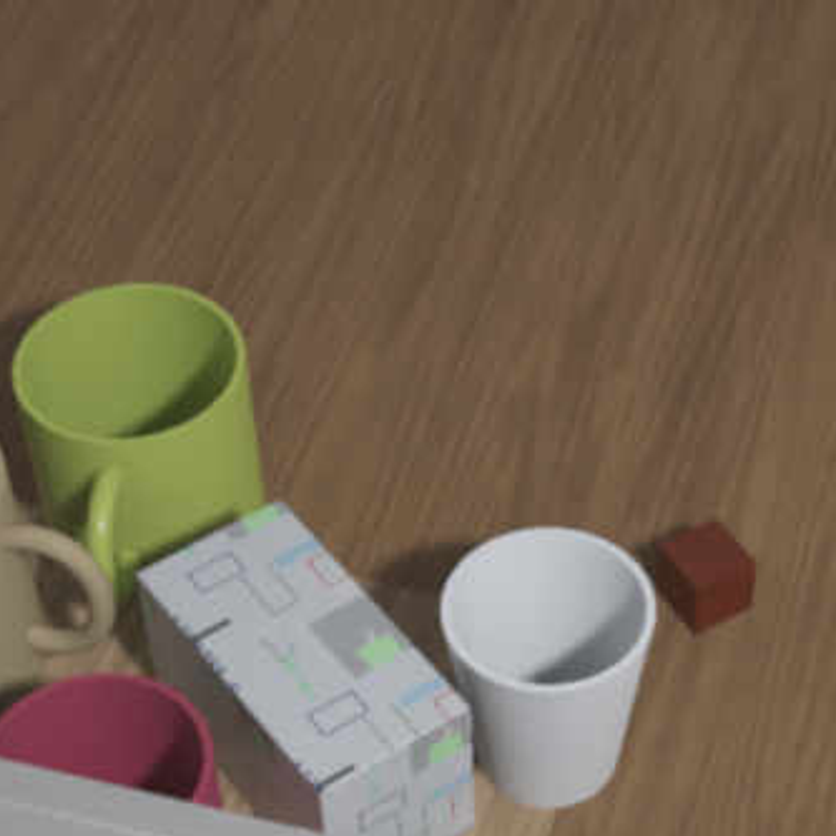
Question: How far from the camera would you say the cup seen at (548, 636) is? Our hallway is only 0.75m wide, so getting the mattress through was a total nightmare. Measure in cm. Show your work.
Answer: True span: about 7.3 cm
Endpoints: (446, 639), (633, 690)
Span in pixels = sqrt((633 - 446)^2 + (690 - 639)^2) = 194 px
Focal length: about 2370 px
Depth = focal length * true span / span in pixels = 2370 * 7.3 / 194 = 89.2 cm
